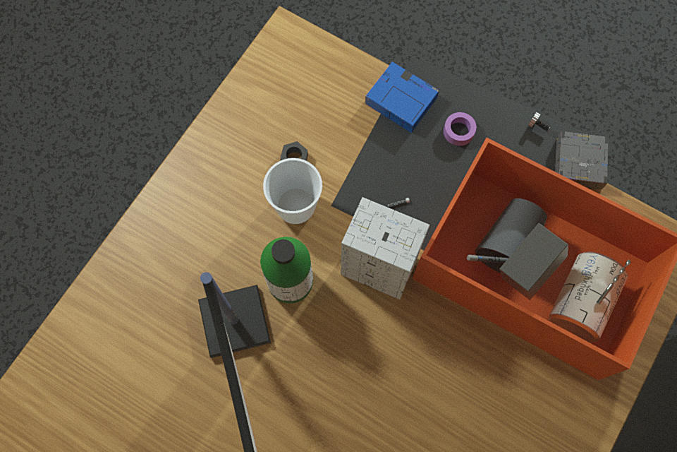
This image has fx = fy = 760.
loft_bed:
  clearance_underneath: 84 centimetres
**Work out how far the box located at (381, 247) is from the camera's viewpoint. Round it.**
97 centimetres.

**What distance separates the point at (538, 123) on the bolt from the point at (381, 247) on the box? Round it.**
39 centimetres.

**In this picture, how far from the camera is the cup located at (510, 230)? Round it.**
106 centimetres.

